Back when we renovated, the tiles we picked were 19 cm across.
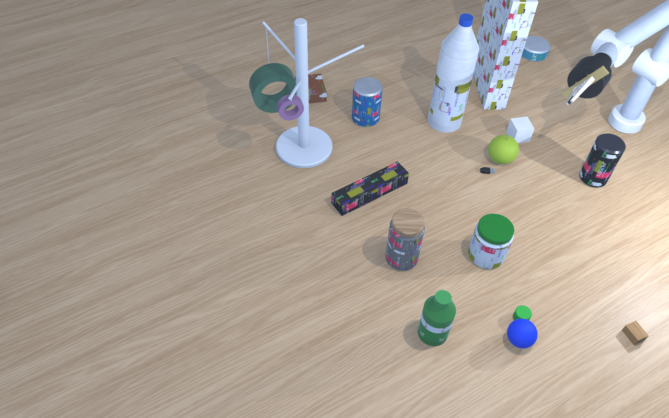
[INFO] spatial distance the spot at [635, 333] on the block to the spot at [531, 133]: 55.9 cm.
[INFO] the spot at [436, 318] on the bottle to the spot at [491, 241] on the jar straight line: 22.2 cm.
